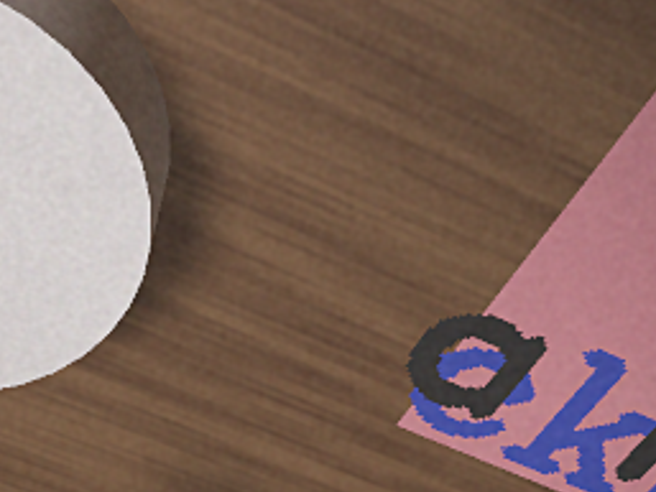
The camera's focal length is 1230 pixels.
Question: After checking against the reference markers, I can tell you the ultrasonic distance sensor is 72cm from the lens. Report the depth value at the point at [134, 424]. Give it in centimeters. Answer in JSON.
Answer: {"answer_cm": 15.7}

